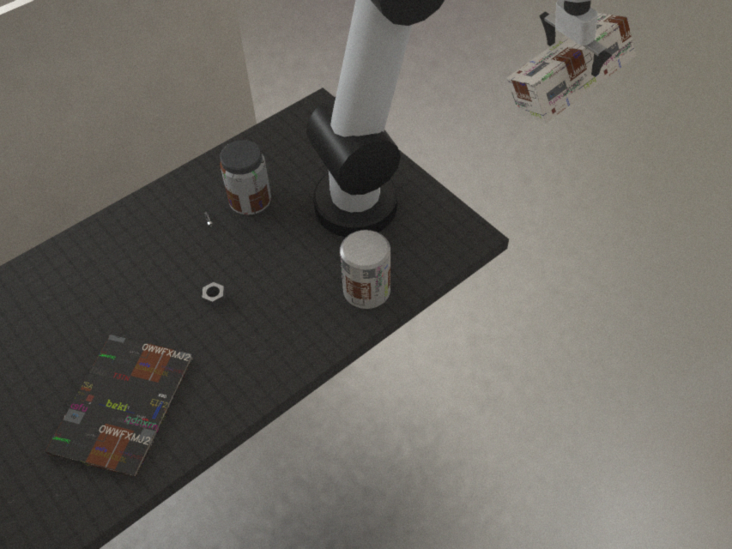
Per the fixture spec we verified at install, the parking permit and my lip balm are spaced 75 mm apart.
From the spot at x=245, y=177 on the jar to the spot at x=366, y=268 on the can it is 274 mm.
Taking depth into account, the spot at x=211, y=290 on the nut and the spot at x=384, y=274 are 281 mm apart.
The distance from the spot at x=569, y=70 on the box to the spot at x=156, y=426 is 852 mm.
